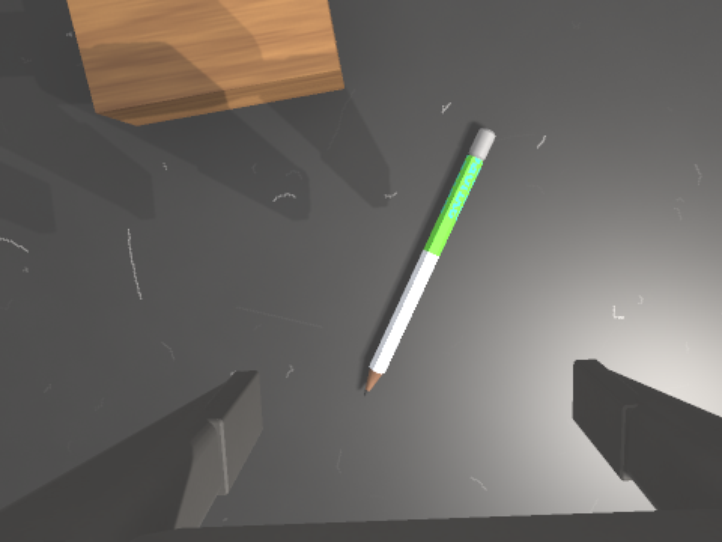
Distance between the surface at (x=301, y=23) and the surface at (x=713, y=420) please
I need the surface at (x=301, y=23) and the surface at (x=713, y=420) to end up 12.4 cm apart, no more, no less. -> 16.3 cm.
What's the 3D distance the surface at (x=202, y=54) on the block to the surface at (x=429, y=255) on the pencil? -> 10.8 cm.
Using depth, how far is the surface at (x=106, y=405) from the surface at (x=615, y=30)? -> 26 cm.
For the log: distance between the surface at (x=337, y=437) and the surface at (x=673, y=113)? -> 19.6 cm.
